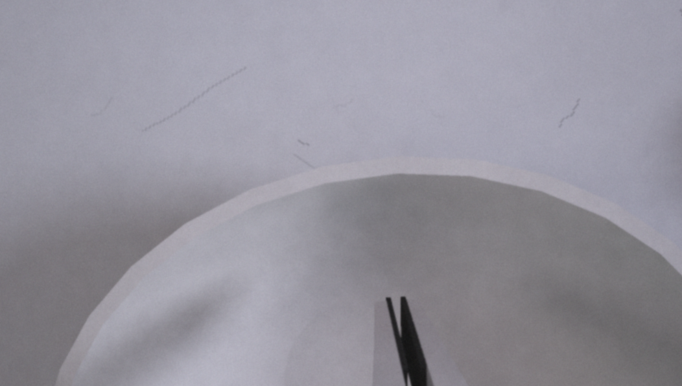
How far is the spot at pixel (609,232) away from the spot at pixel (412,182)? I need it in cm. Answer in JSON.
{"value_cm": 3.8}
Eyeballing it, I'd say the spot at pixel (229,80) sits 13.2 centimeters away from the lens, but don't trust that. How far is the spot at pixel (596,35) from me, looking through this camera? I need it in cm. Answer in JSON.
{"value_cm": 11.8}
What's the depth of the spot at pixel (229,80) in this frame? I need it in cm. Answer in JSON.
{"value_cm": 12}
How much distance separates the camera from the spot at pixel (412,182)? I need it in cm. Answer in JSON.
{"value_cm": 8.8}
